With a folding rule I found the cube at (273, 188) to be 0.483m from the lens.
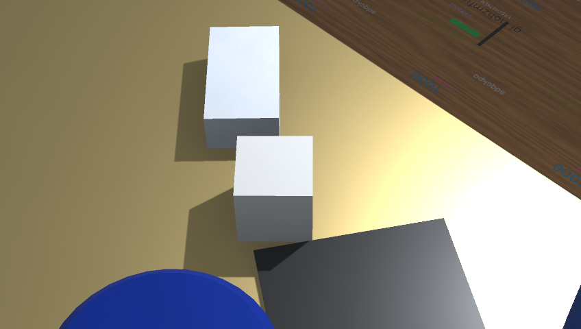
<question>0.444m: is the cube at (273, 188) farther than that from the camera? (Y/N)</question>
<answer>Y</answer>
